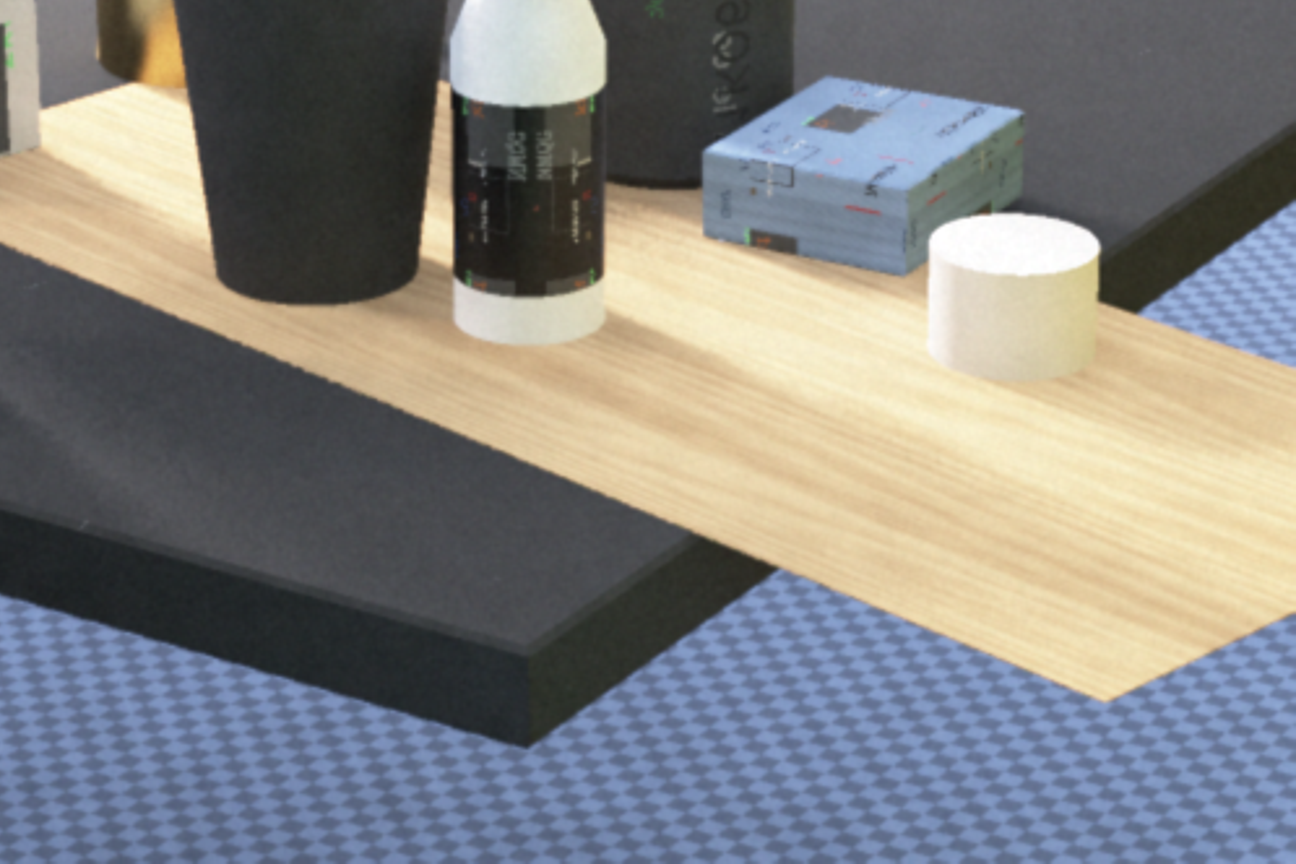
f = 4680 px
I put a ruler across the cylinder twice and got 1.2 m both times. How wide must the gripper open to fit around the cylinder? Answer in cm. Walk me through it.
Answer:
1.2 m can't be right, so I'll go by the picture.
Depth: about 134.6 cm
Opposite edges: (930, 297), (1096, 297)
Size in pixels = 1096 - 930 = 166 px
Real size = depth * size in pixels / focal length = 134.6 * 166 / 4680 = 4.8 cm
